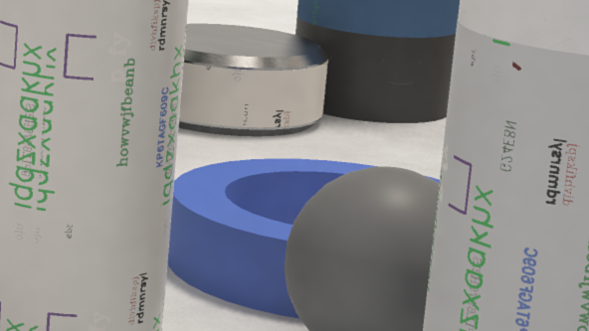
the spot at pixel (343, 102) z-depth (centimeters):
87
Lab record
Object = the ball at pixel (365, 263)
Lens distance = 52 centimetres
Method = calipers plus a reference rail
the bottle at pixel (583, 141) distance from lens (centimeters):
44
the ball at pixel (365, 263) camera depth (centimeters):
52
